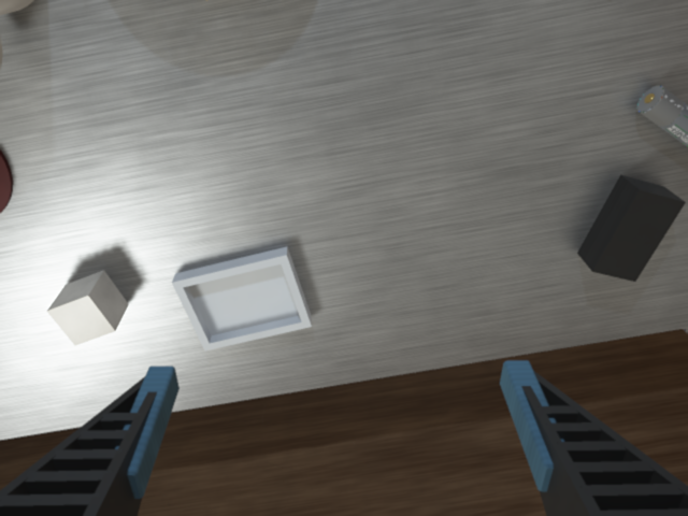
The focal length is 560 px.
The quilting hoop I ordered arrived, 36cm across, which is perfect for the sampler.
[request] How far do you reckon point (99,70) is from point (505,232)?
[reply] About 31.7cm
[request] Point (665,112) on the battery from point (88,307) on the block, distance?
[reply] About 43.4cm
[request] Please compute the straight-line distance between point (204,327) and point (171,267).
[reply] About 5.9cm
